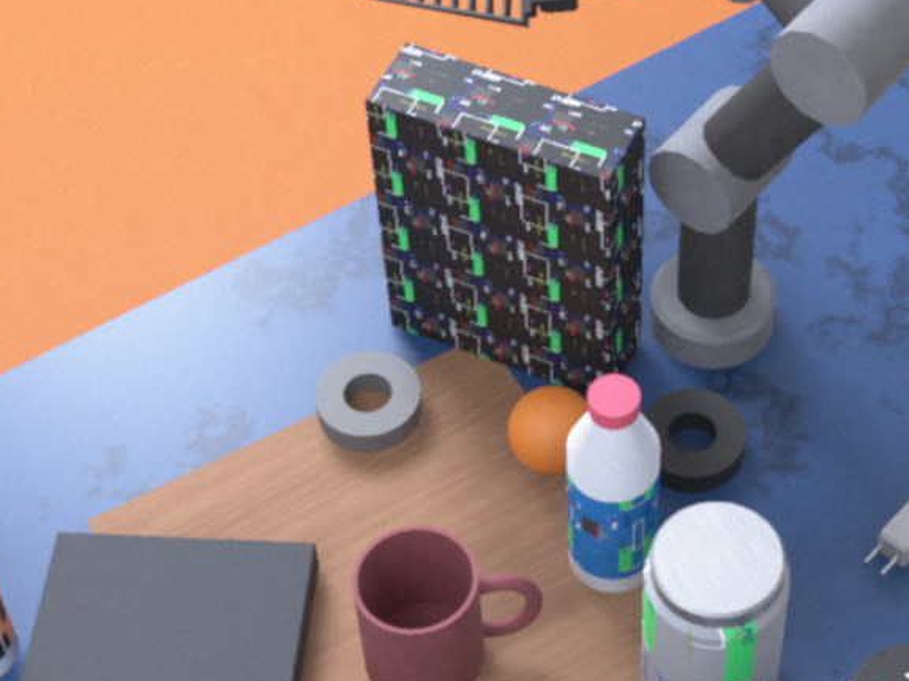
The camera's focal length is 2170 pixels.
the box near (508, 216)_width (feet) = 0.6
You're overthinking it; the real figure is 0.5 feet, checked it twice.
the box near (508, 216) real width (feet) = 0.5
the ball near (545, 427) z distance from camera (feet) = 3.9
